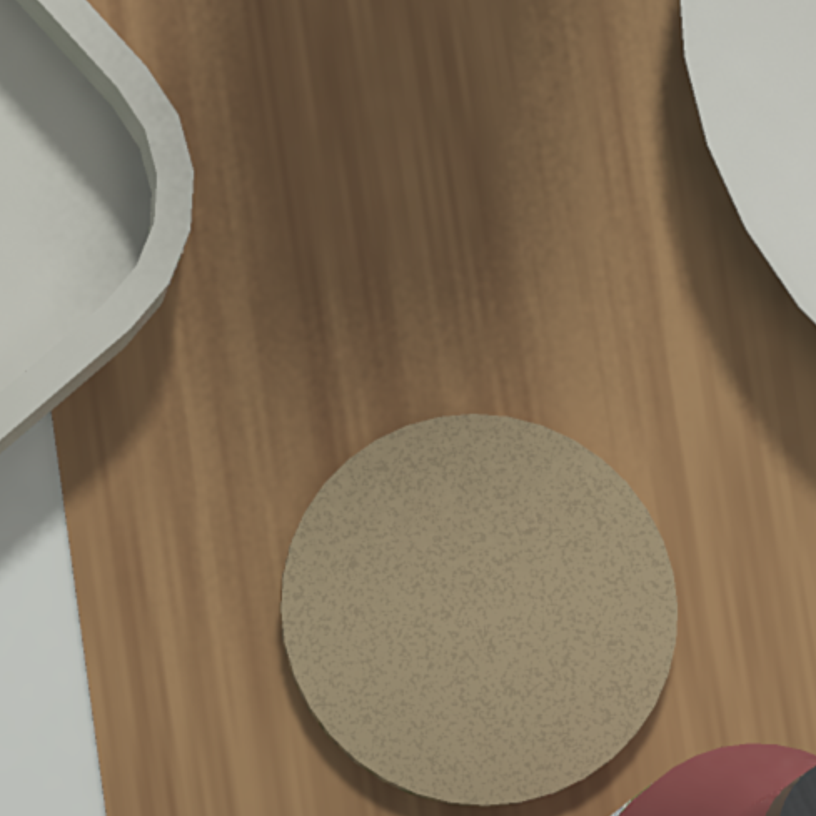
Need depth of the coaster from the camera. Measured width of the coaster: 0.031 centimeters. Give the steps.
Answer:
0.031 centimeters can't be right, so I'll go by the picture.
Actual span ≈ 8.6 cm
Edges: (338, 470), (617, 750)
Span in pixels = √((617 - 338)² + (750 - 470)²) = 395 px
Focal length ≈ 5200 px
Depth = focal length × actual span / span in pixels = 5200 × 8.6 / 395 = 113.2 cm
